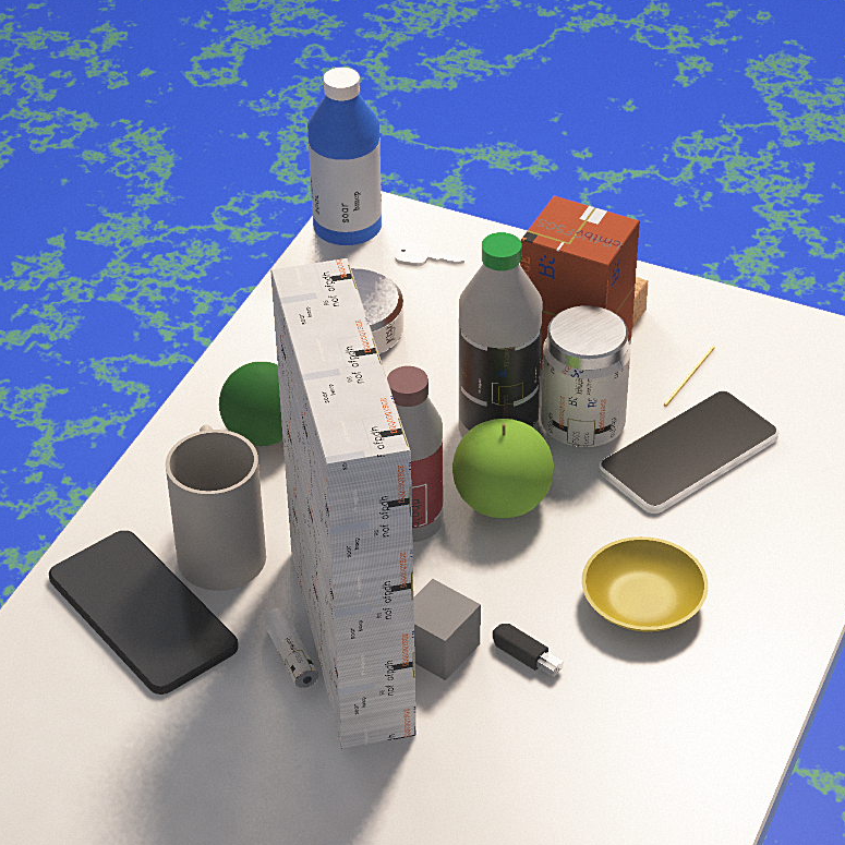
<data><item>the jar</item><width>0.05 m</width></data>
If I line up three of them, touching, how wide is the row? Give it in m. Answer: 0.15
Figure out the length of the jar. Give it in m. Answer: 0.08
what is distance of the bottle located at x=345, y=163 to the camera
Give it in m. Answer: 1.41
